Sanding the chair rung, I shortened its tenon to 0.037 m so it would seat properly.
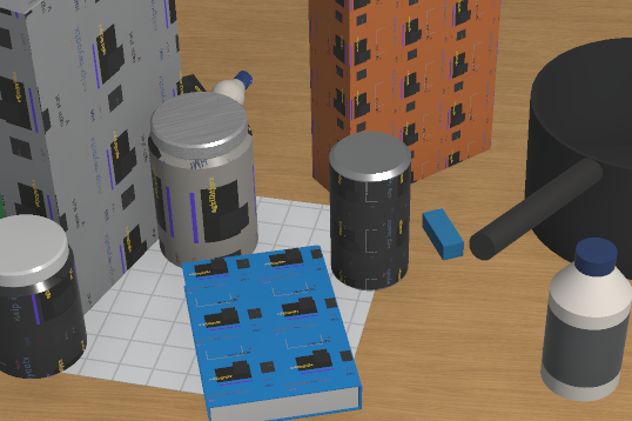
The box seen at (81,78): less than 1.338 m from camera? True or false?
True.
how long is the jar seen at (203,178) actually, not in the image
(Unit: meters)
About 0.139 m.
